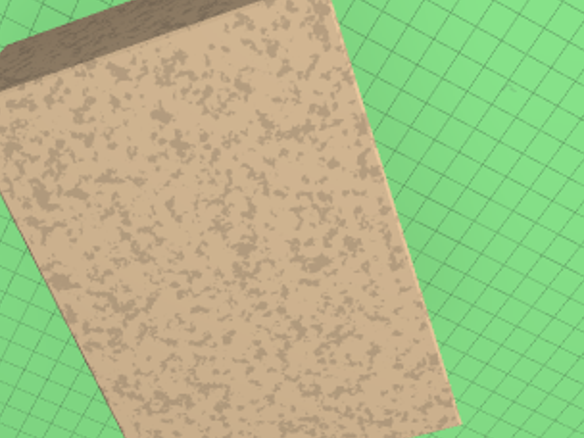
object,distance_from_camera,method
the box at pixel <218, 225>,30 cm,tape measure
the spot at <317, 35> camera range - 27.4 cm
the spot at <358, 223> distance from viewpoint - 30.2 cm
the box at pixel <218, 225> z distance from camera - 30 cm
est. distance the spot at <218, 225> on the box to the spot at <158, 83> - 5 cm
